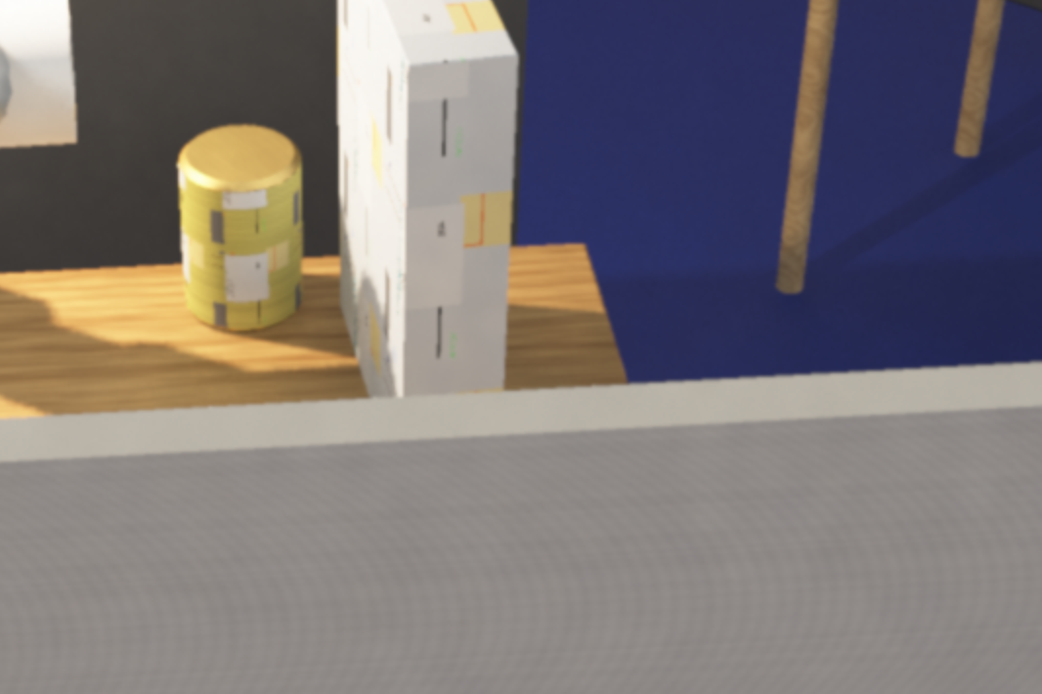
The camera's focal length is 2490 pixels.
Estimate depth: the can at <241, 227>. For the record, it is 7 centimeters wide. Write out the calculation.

Physical size = 7.0 cm, as given
Opposite edges: (183, 229), (300, 227)
Size in pixels = sqrt((300 - 183)^2 + (229 - 227)^2) = 117 px
Distance from the camera = focal length * physical size / size in pixels = 2490 * 7.0 / 117 = 149.0 cm
